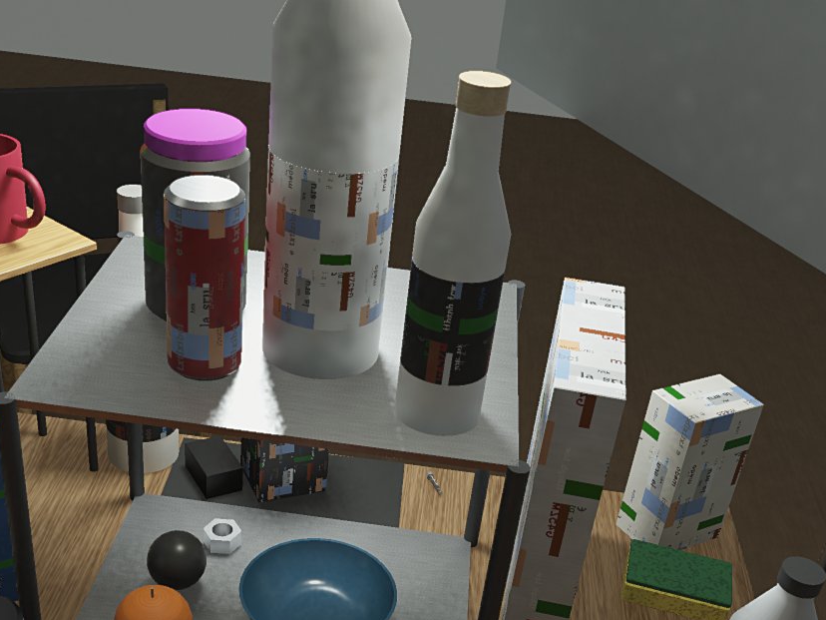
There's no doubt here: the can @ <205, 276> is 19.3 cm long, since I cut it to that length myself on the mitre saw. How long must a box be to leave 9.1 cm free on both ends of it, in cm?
37.5 cm
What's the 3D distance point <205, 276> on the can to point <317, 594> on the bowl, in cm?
approx. 53.9 cm
